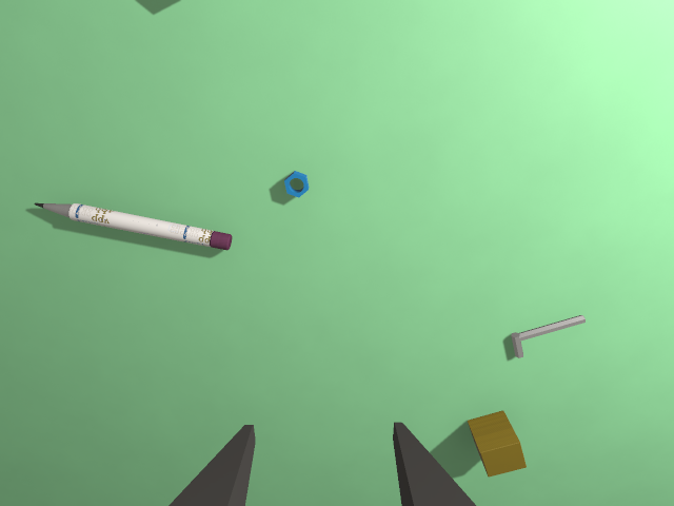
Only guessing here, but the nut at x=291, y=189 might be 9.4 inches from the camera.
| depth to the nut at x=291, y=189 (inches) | 11 |
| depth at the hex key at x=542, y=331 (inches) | 13.2 |
